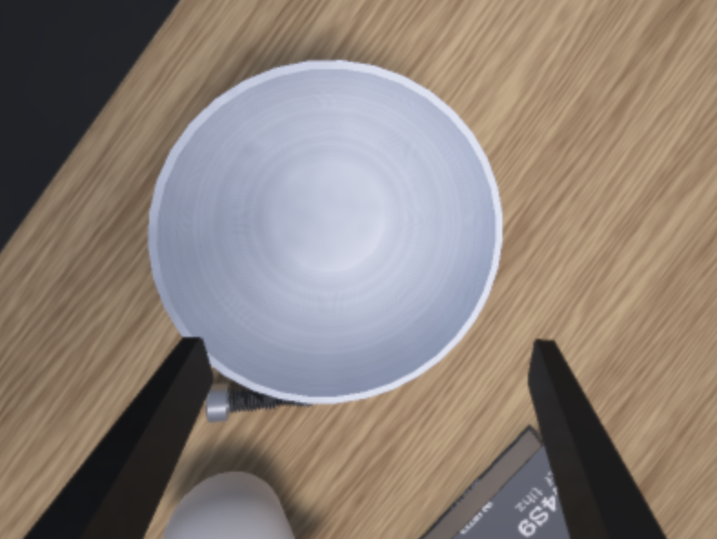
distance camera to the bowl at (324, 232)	23.6 centimeters.
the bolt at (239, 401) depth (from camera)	24.8 centimeters.
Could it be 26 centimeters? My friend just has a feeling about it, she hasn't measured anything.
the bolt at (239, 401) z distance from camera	24.8 centimeters.
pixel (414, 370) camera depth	20.7 centimeters.
